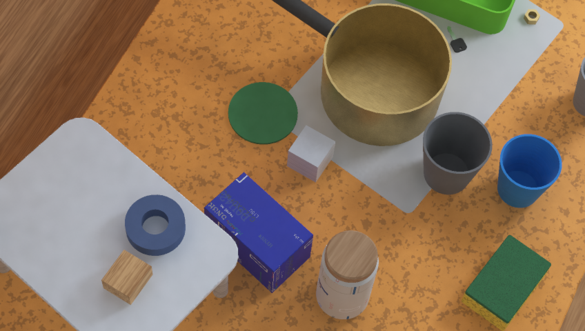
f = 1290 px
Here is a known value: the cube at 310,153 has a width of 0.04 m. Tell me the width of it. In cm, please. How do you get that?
True size = 4.0 cm (from the question)
There's nothing to calculate: the width is 4.0 cm.
